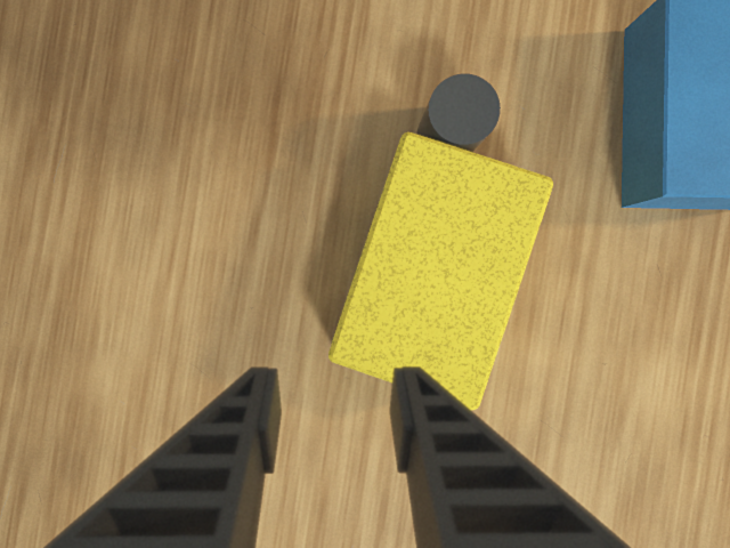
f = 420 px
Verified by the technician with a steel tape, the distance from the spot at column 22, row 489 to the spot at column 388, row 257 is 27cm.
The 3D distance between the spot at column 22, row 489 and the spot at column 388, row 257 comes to 27cm.
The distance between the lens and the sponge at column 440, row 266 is 22cm.
